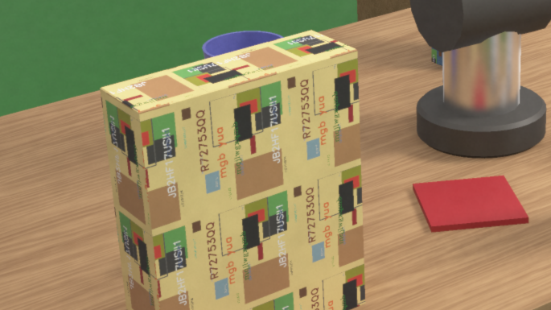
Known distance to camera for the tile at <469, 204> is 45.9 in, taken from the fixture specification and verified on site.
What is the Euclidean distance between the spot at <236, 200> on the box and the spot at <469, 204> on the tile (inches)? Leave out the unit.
12.6
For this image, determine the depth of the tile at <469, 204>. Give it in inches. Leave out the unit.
45.9
